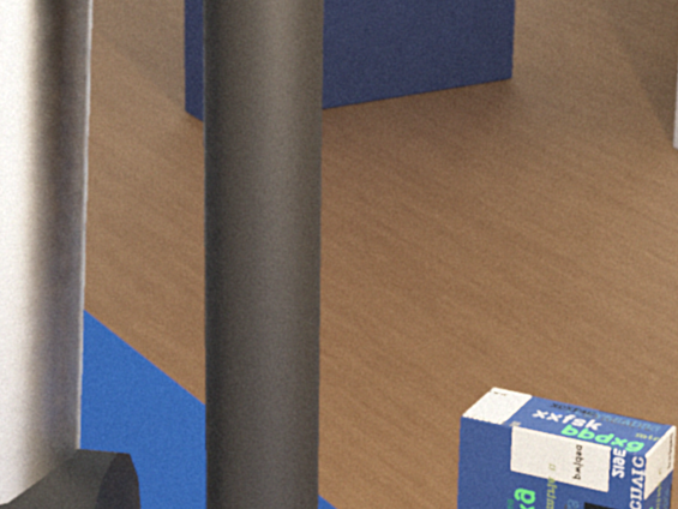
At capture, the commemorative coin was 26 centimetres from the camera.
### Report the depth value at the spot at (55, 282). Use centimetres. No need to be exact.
102

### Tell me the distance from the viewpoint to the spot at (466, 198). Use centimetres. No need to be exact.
409

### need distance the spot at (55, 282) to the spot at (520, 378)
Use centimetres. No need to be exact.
245

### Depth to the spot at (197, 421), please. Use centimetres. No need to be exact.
152

